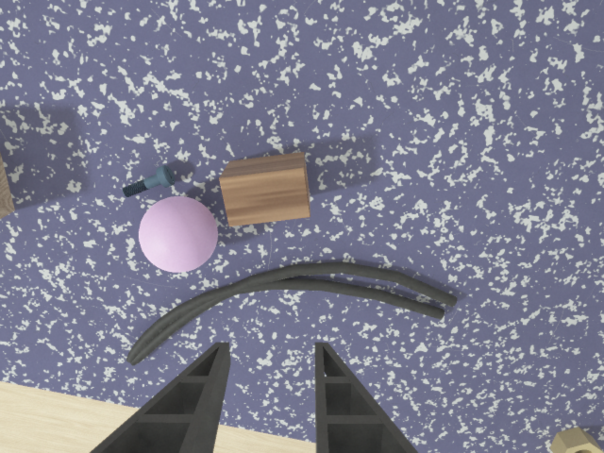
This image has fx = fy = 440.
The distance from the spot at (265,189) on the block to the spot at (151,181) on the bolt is 6.6 cm.
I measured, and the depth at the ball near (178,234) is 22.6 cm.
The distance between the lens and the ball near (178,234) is 22.6 cm.
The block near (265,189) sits 22.3 cm from the camera.
